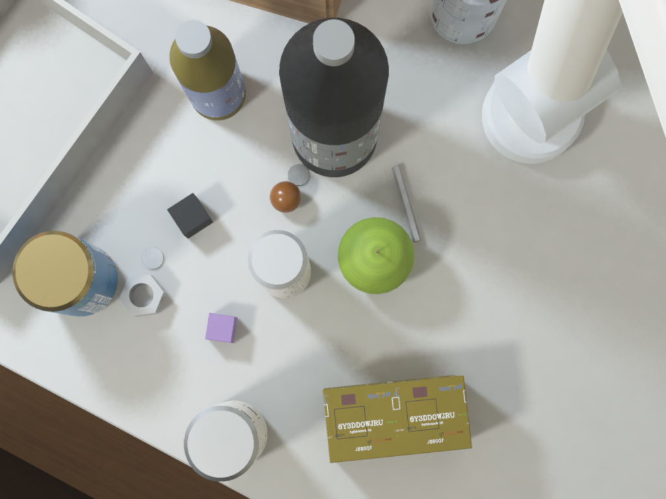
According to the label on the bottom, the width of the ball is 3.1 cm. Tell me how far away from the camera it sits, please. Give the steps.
Real size = 3.1 cm (your figure)
Edges: (270, 197), (301, 197)
Apparent size = 301 - 270 = 31 px
Focal length ~ 1010 px
Depth = focal length * real size / apparent size = 1010 * 3.1 / 31 = 101.0 cm
